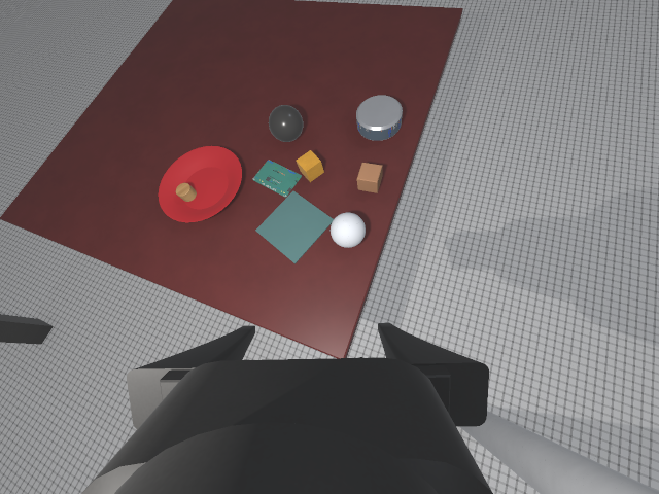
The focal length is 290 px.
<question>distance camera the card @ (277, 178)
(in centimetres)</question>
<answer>56 centimetres from the camera.</answer>
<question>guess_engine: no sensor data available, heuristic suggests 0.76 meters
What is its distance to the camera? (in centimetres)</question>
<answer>56 centimetres.</answer>
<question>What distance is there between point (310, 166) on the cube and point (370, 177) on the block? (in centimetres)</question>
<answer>About 11.1 centimetres.</answer>
